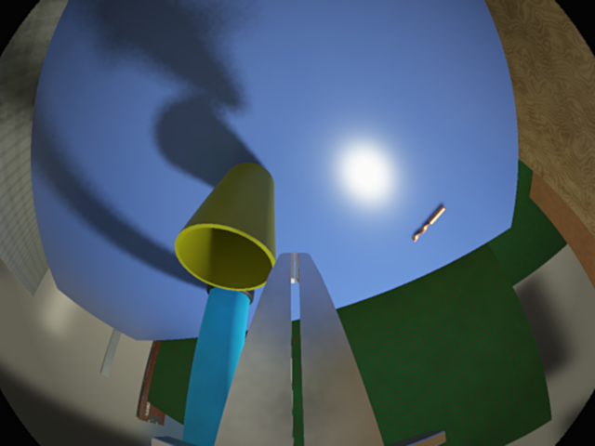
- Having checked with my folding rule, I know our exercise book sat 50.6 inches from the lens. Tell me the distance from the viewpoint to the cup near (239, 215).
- Approx. 5.2 inches.
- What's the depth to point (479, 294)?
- Approx. 14.6 inches.
